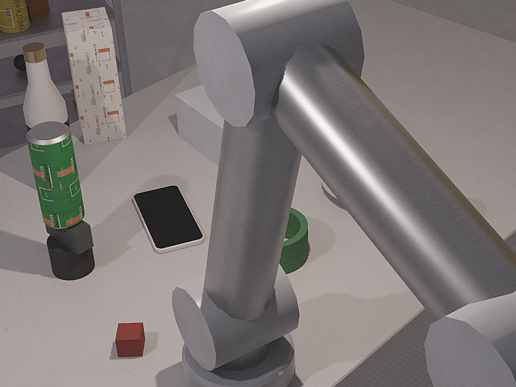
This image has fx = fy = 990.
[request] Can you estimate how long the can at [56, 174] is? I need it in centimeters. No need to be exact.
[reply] 14 cm.
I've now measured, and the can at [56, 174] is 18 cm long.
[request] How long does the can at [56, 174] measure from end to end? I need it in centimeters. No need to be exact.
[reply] 18 cm.
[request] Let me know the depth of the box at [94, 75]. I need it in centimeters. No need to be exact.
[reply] 197 cm.
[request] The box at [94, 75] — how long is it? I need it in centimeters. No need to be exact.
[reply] 27 cm.
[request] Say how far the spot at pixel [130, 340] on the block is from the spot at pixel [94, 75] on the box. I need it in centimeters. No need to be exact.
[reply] 66 cm.
